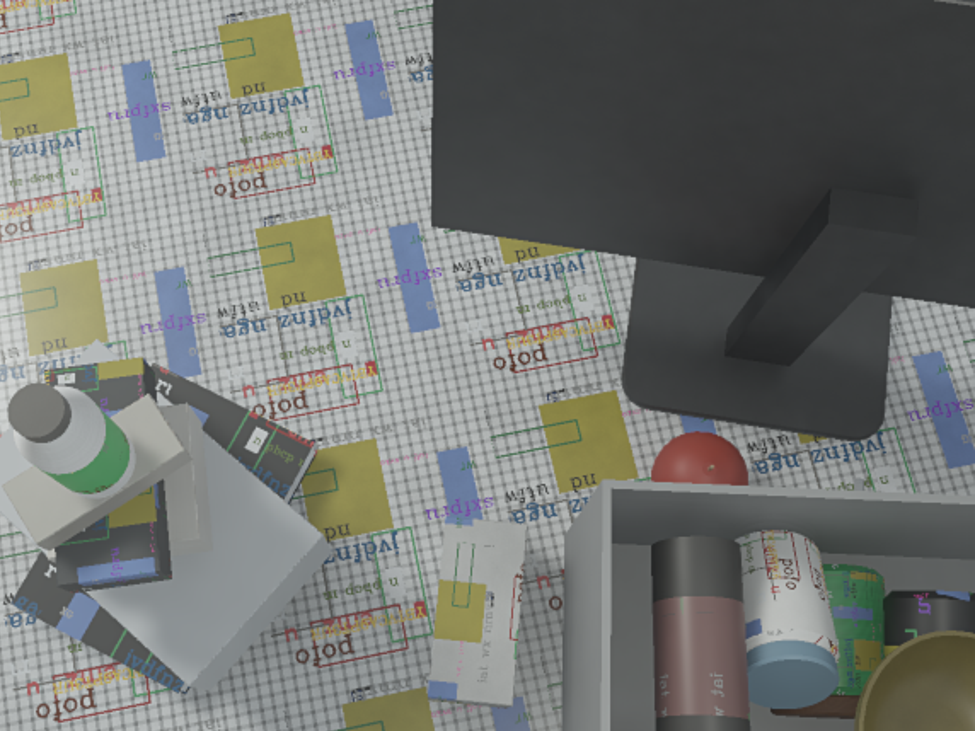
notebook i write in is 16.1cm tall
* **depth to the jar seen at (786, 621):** 78.8cm
